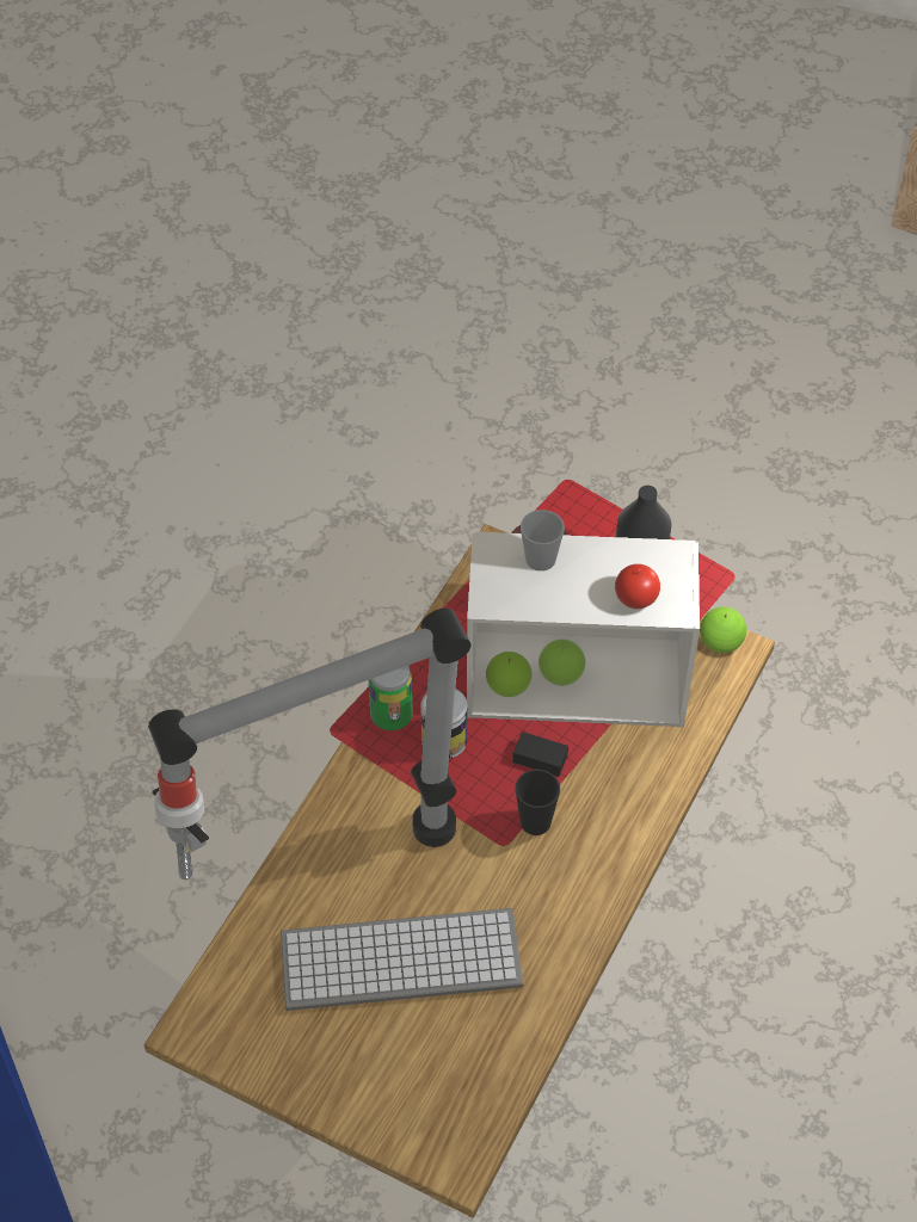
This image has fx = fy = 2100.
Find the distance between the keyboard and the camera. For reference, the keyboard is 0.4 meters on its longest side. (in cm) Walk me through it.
Real span = 40.0 cm (as stated)
Edge pixels: (283, 970), (517, 947)
Span in the image = sqrt((517 - 283)^2 + (970 - 947)^2) = 235 px
Distance = focal length * real span / span in the image = 2100 * 40.0 / 235 = 357.4 cm
